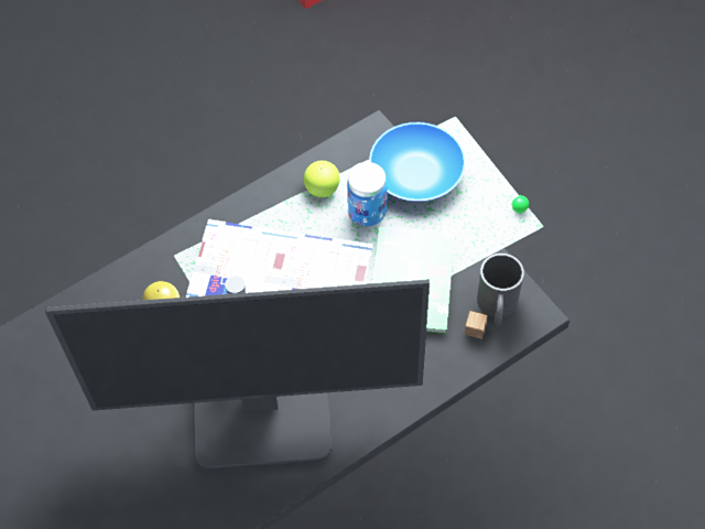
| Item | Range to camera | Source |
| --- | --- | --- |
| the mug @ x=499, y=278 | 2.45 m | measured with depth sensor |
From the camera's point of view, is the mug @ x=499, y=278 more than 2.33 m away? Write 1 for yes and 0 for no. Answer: 1
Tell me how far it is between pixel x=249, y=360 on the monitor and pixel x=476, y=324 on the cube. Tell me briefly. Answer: 0.5 m
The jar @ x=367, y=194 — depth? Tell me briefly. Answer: The depth is 2.44 m.
